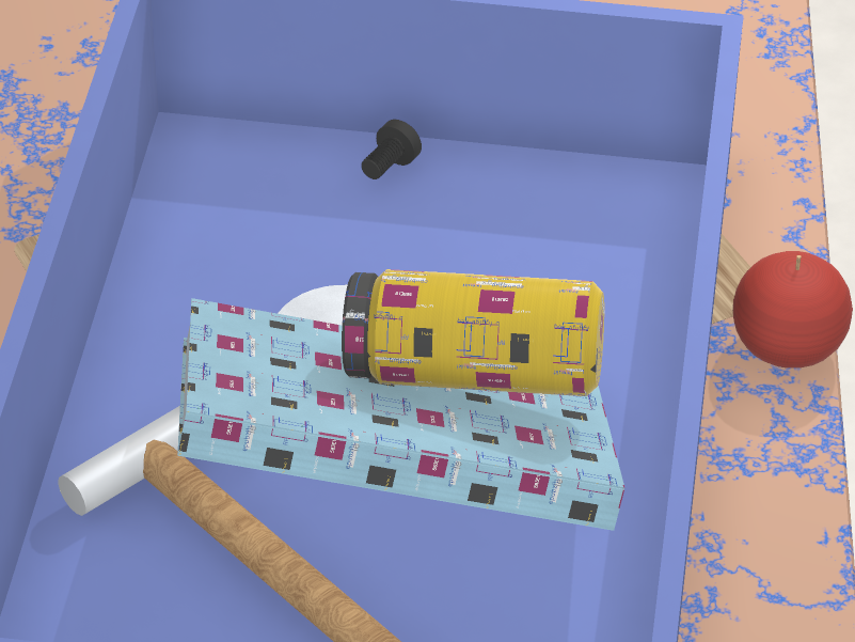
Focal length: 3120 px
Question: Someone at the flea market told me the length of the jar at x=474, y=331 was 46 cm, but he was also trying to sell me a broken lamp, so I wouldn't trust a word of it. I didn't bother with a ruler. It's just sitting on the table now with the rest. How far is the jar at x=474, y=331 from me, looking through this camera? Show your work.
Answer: Actual size ≈ 14.8 cm
Edge pixels: (343, 324), (602, 339)
Apparent size = √((602 - 343)² + (339 - 324)²) = 259 px
Distance = focal length · actual size / apparent size = 3120 · 14.8 / 259 = 178.3 cm
